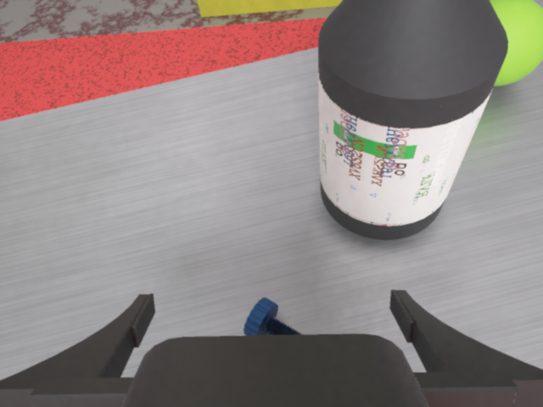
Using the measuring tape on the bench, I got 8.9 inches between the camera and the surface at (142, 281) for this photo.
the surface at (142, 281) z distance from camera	8.9 inches
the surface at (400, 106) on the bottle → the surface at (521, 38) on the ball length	5.8 inches
